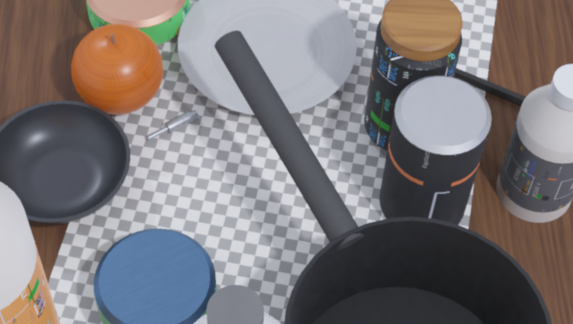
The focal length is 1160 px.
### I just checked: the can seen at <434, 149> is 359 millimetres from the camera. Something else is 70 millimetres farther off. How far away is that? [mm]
429 millimetres

